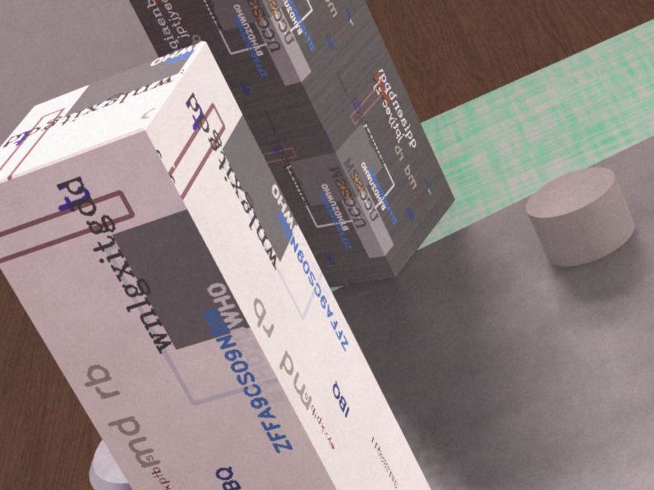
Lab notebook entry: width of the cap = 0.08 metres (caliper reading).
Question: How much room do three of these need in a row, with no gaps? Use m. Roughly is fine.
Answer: 0.24 metres

